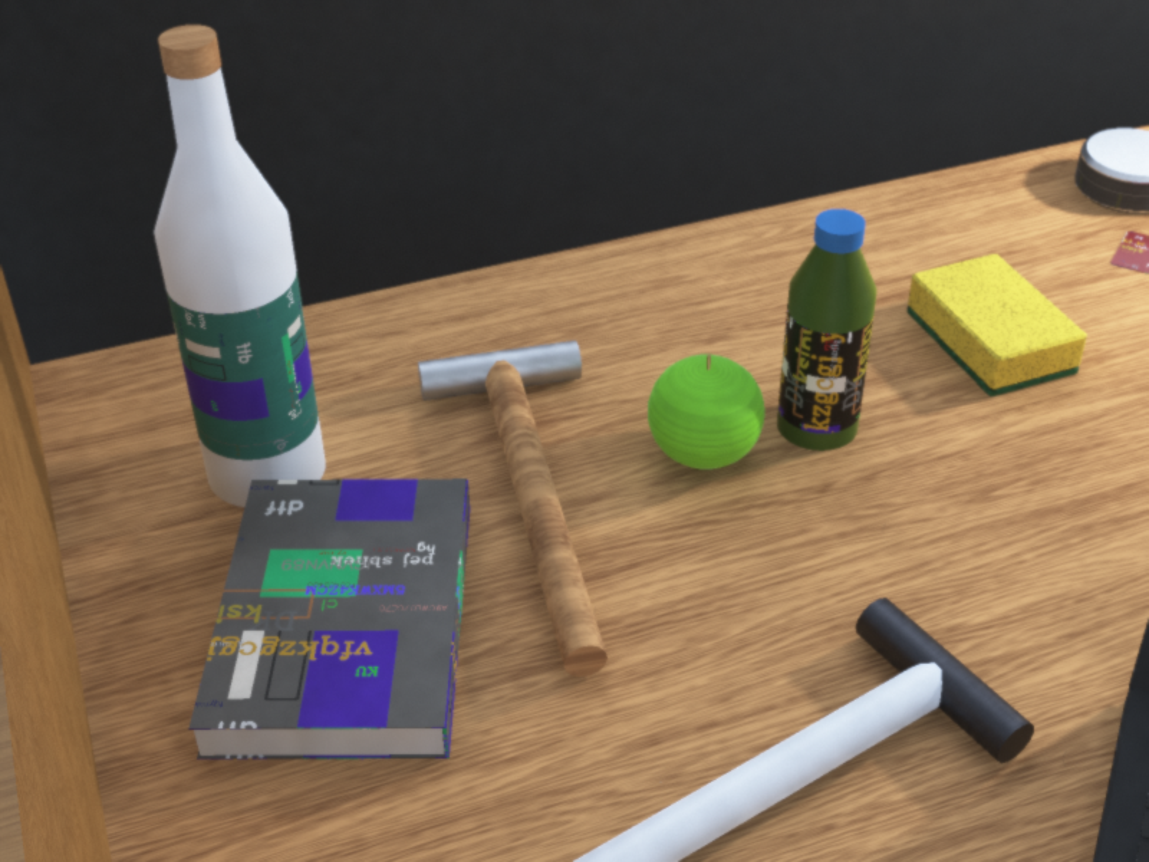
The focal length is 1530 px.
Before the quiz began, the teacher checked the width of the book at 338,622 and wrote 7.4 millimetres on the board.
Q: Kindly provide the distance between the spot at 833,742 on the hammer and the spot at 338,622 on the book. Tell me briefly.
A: I'd say 279 millimetres.
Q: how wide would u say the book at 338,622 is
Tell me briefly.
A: About 136 millimetres, going by the photo. Is 7.4 millimetres a typo?
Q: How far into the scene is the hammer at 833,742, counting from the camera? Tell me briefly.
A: It's 790 millimetres away.
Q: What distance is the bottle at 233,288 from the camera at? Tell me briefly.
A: Roughly 864 millimetres.
